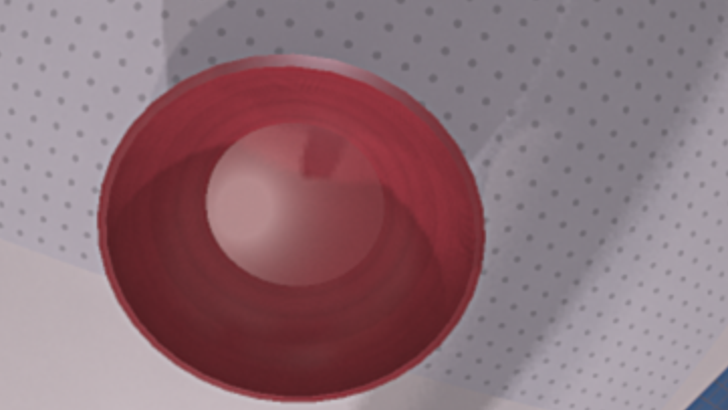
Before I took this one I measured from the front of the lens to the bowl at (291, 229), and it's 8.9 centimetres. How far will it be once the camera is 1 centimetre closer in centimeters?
Going by the figure you gave, it's 7.9 centimetres.
